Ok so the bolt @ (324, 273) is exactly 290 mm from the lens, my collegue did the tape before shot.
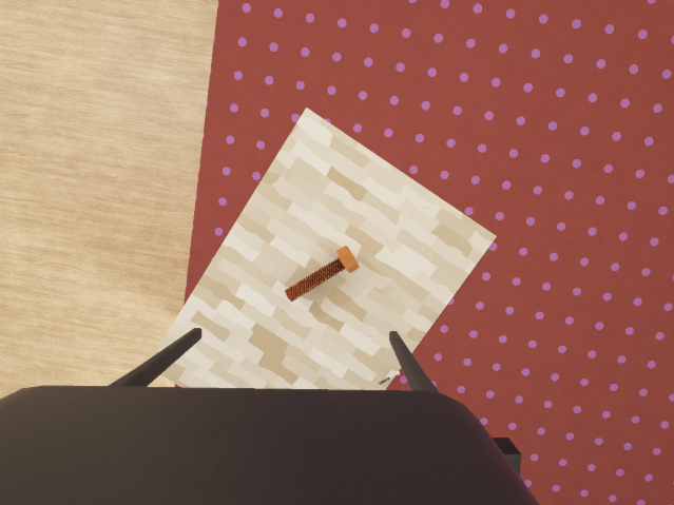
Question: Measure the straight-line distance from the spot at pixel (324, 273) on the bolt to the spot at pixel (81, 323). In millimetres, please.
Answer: 1109 mm

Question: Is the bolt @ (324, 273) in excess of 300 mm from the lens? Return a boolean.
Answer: false

